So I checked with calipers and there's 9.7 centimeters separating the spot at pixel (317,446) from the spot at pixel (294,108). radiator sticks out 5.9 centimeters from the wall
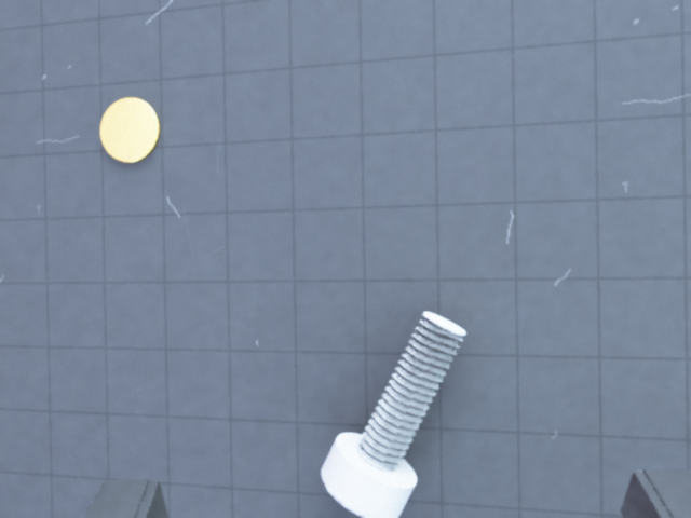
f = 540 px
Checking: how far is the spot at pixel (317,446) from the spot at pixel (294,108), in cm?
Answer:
9.7 centimeters.
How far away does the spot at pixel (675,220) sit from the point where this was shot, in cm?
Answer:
Approximately 13.6 centimeters.
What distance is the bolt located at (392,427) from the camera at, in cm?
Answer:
Approximately 13.5 centimeters.
